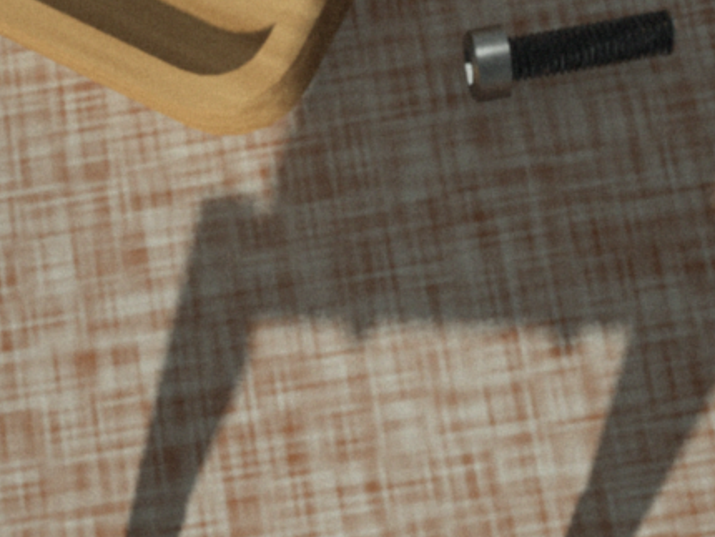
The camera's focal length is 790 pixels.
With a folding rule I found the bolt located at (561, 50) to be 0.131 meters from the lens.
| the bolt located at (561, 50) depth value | 0.131 meters. |
